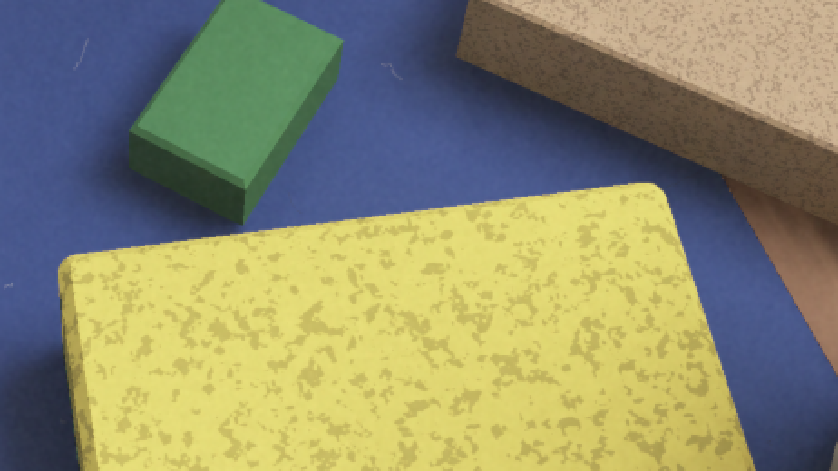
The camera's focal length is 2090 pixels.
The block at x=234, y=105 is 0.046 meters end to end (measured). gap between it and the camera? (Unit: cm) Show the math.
Physical span = 4.6 cm (as stated)
Edges: (178, 190), (291, 15)
Span in pixels = sqrt((291 - 178)^2 + (190 - 15)^2) = 208 px
Depth = focal length * physical span / span in pixels = 2090 * 4.6 / 208 = 46.2 cm
